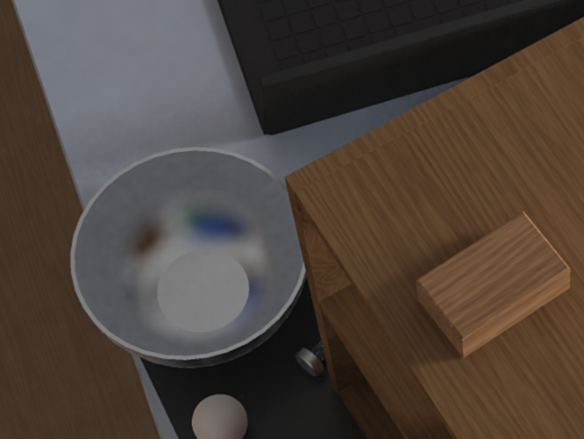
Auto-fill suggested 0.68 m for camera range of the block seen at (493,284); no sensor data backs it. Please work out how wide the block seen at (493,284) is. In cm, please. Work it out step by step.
Depth ≈ 123.3 cm
Edge pixels: (469, 246), (518, 320)
Apparent size = √((518 − 469)² + (320 − 246)²) = 89 px
Focal length ≈ 2120 px
Real size = depth × apparent size / focal length = 123.3 × 89 / 2120 = 5.2 cm
